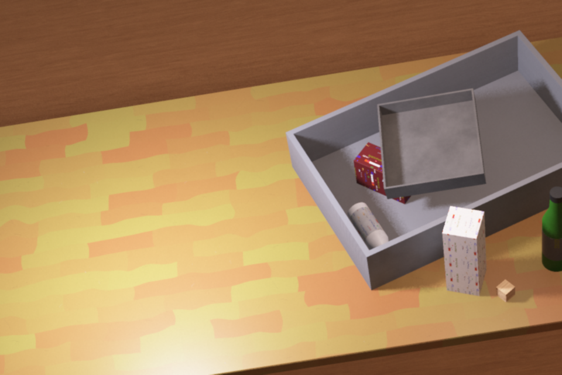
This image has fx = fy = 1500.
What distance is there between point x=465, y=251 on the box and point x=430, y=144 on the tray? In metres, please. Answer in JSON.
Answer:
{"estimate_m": 0.34}
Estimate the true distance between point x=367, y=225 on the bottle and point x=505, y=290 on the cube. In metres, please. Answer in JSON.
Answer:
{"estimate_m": 0.33}
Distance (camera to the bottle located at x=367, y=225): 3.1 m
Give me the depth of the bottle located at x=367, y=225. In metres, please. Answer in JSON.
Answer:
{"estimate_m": 3.1}
